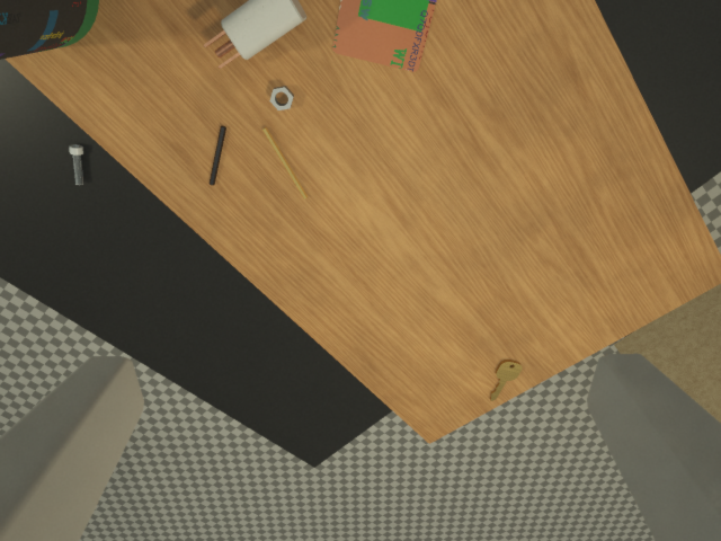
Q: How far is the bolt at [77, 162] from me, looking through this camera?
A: 318 mm
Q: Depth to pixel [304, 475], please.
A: 1829 mm
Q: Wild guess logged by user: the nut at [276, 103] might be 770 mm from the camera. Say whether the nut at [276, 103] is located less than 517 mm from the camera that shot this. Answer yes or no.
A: yes
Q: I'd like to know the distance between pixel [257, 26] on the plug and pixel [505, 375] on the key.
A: 330 mm
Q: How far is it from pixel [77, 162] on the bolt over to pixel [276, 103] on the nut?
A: 139 mm
